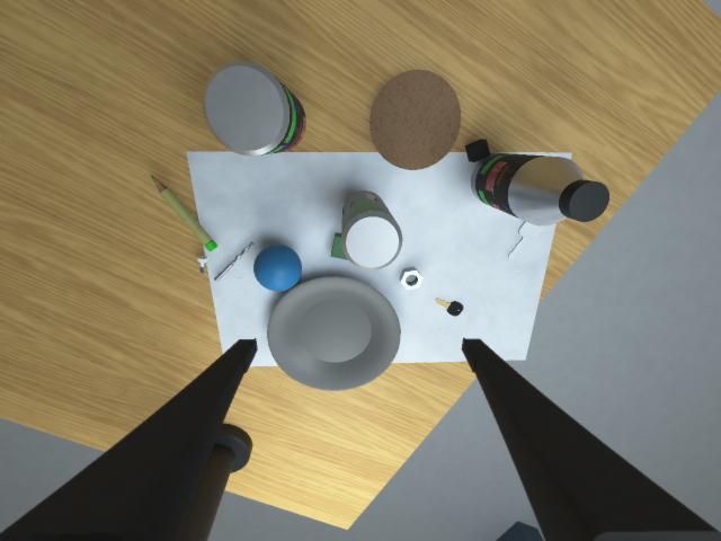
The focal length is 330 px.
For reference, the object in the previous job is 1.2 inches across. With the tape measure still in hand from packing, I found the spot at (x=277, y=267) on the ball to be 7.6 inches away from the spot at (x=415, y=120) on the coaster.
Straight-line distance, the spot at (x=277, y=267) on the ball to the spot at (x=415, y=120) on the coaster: 7.6 inches.
